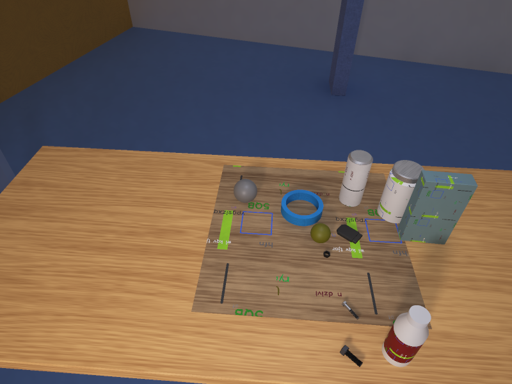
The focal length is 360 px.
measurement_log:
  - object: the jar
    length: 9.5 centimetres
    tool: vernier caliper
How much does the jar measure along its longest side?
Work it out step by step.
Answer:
Actual size = 9.5 cm, as given
Answer: 9.5 cm
